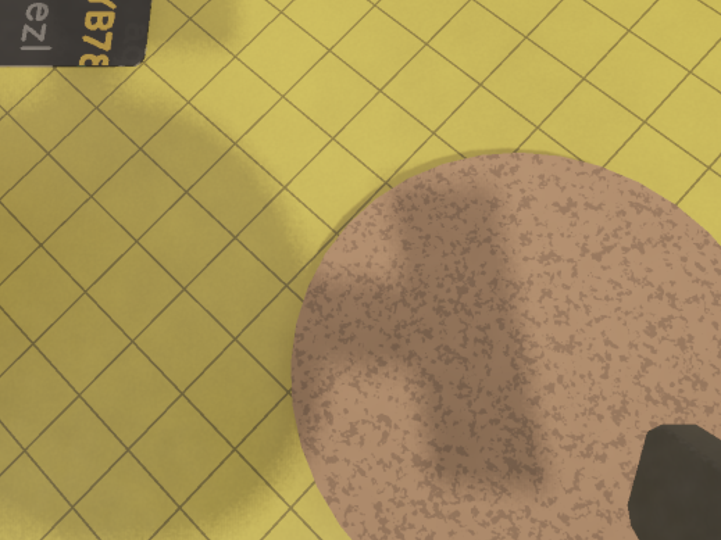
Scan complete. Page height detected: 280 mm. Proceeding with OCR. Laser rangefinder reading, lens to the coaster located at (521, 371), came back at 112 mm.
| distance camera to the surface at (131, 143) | 121 mm |
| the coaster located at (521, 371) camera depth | 112 mm |
